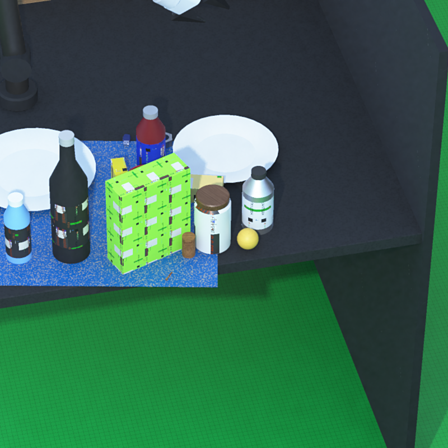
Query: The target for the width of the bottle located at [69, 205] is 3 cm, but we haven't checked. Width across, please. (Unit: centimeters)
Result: 7 cm.
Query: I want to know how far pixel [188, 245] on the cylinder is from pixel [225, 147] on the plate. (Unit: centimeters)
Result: 35 cm.
